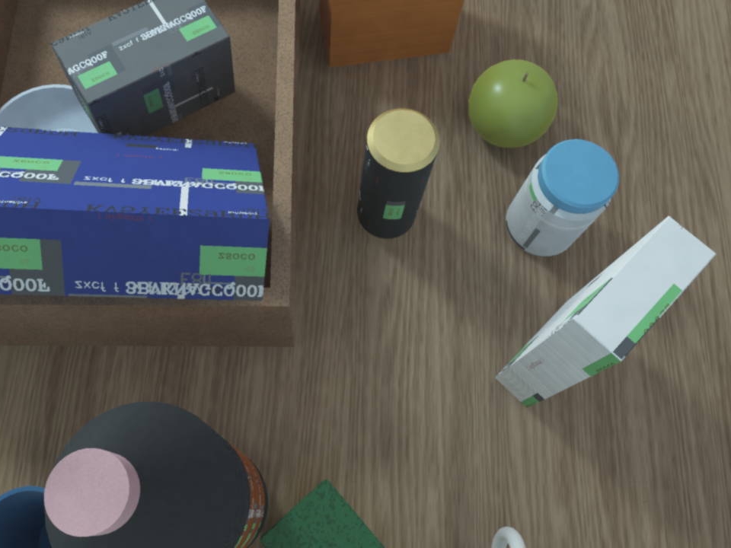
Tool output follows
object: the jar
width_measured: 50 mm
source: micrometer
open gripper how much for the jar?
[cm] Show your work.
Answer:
Physical span: about 5.0 cm, as given
Answer: 5.0 cm
